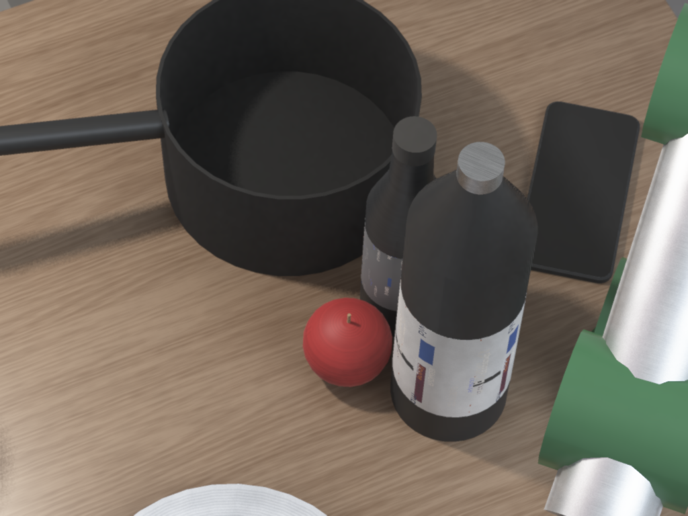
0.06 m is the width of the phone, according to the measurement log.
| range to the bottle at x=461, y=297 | 1.26 m |
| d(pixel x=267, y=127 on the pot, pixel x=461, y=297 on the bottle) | 0.29 m |
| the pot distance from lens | 1.51 m |
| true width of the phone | 0.06 m |
